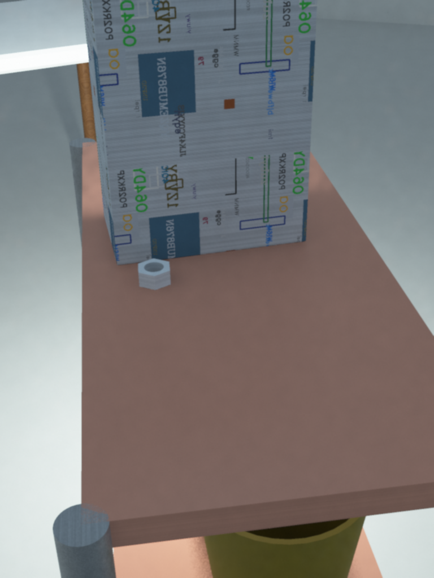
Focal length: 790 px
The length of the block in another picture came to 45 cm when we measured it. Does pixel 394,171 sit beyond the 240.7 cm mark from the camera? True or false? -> false
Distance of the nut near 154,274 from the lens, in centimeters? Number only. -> 39.9
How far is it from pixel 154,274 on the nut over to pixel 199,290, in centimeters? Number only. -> 2.4
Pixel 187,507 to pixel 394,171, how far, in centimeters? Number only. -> 182.4
